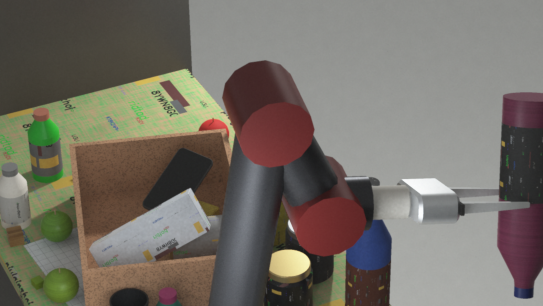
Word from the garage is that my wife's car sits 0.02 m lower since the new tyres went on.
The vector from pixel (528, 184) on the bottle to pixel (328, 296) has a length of 0.56 m.
